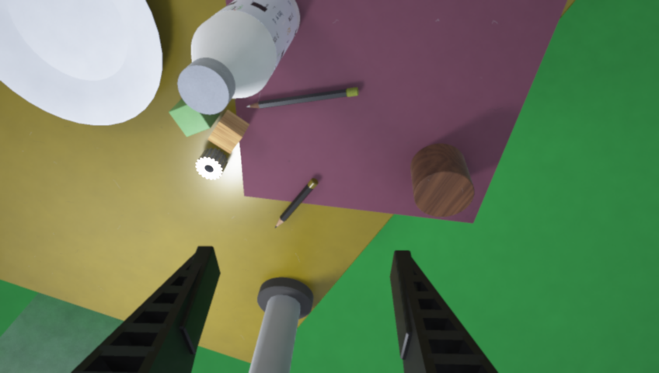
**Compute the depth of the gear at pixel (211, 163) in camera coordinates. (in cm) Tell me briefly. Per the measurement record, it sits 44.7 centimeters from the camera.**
Depth: 44.7 centimeters.

